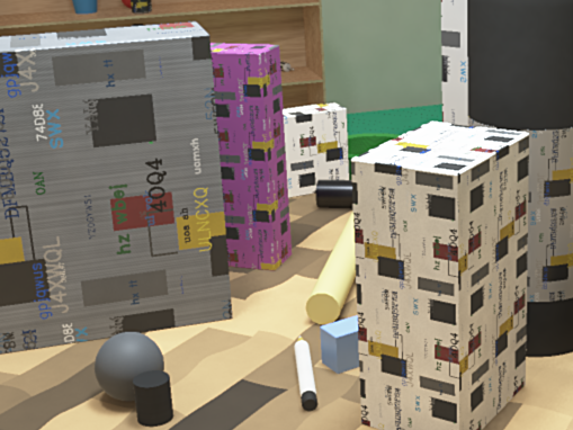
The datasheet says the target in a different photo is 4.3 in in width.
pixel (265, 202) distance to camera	33.7 in
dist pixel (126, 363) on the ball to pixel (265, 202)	9.2 in
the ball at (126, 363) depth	26 in
